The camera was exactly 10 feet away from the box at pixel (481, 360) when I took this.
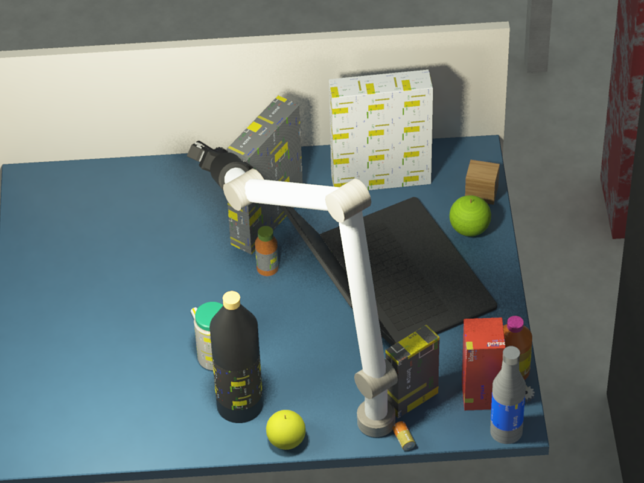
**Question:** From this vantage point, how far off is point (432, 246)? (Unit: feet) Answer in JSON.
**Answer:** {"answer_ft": 10.9}

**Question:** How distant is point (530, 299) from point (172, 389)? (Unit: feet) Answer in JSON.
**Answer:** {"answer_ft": 3.9}

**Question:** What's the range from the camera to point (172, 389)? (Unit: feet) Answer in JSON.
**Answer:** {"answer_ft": 10.4}

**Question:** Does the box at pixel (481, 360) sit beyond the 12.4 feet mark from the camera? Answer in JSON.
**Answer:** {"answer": false}

